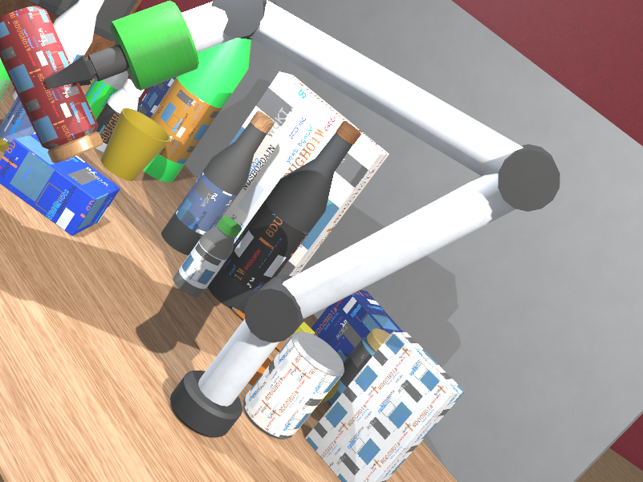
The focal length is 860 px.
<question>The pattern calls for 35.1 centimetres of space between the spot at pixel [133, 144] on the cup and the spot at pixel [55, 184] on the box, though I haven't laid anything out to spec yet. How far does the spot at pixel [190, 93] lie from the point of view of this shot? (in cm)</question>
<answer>140.8 centimetres</answer>
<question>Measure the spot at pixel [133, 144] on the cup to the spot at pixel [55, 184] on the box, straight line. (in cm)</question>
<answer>25.9 centimetres</answer>
